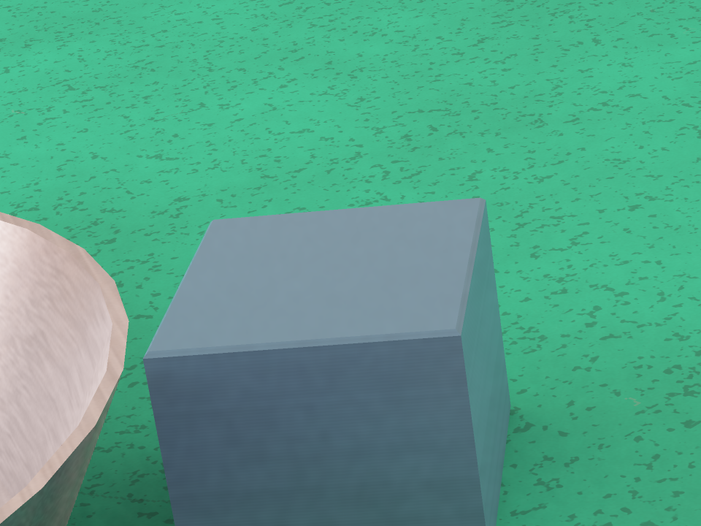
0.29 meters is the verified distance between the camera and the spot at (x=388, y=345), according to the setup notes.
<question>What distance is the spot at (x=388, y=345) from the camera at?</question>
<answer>0.29 meters.</answer>
